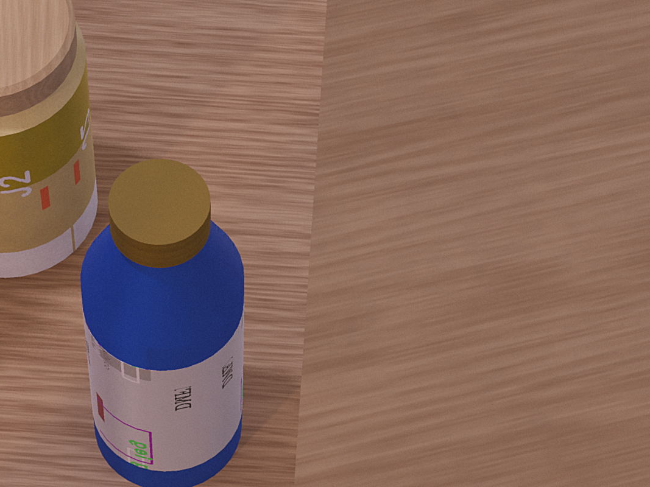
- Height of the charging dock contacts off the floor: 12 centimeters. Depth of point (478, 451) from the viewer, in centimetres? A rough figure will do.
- Roughly 164 centimeters
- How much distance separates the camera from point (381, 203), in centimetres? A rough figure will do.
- Roughly 175 centimeters
